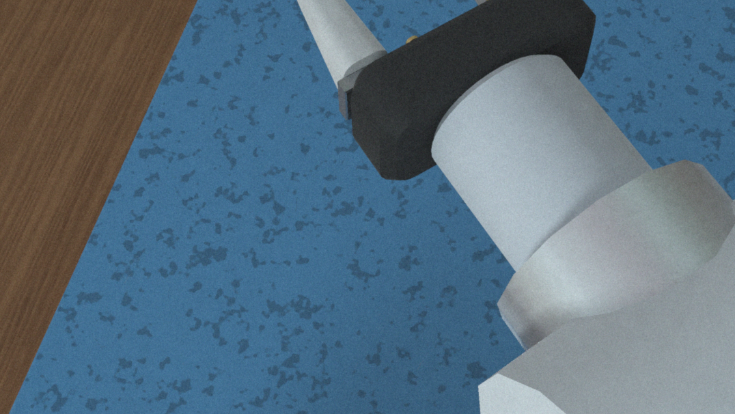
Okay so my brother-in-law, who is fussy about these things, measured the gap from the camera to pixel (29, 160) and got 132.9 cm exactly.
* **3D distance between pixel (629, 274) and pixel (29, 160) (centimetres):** 109.4
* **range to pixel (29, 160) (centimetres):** 132.9
